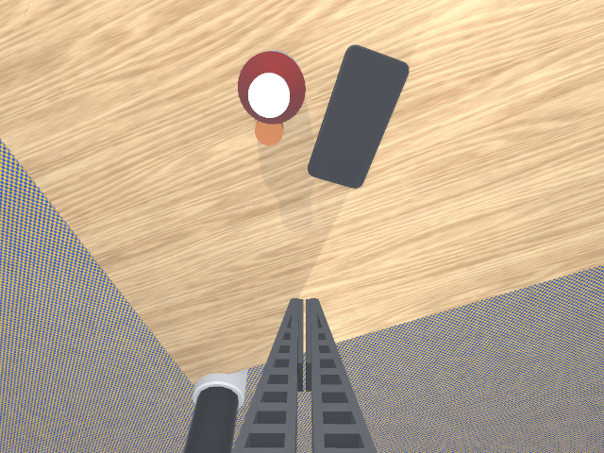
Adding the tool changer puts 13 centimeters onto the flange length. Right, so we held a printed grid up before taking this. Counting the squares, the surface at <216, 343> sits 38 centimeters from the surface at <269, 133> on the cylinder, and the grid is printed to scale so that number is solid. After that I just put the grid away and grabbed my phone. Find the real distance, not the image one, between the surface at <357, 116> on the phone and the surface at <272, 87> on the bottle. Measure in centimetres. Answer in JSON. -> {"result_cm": 18.6}
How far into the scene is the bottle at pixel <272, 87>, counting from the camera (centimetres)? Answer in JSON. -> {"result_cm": 25.5}
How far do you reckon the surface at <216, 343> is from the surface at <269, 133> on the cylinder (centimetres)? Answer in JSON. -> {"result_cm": 38}
